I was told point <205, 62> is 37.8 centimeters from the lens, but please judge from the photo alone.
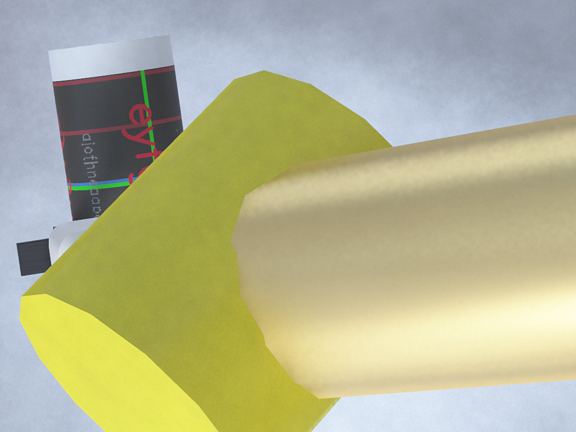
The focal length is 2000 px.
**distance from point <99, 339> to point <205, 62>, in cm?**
67.2

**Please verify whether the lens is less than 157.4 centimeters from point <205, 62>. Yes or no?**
yes

